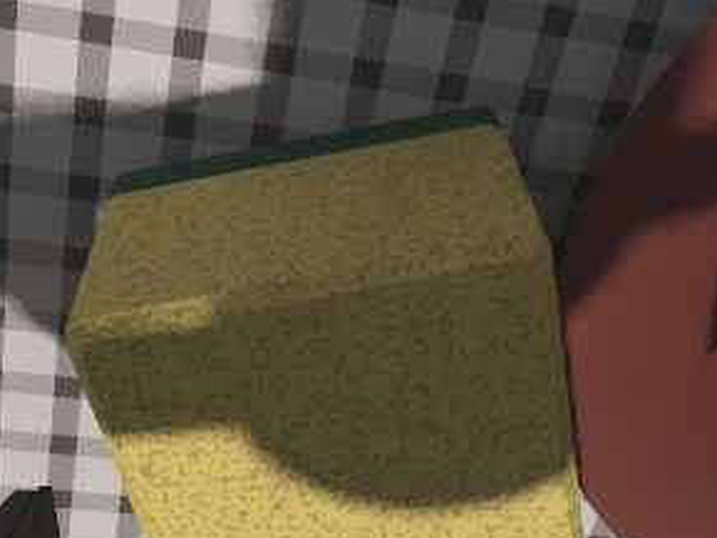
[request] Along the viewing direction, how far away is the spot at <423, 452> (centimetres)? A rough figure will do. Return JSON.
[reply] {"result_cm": 14}
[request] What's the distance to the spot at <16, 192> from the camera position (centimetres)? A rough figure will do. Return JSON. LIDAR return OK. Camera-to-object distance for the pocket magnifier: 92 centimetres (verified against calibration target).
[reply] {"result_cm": 16}
